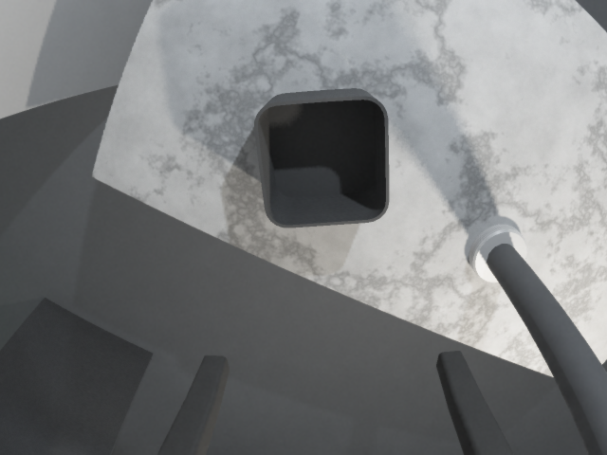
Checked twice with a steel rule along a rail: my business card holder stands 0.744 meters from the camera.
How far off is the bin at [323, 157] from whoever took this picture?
0.469 meters
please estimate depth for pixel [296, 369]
1.634 meters
